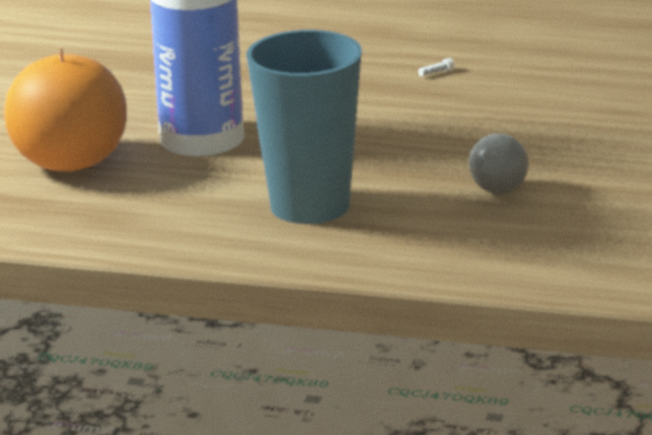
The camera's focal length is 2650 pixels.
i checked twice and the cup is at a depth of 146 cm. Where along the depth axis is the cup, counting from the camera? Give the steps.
Distance = 146.0 cm (as stated)
Answer: 146.0 cm
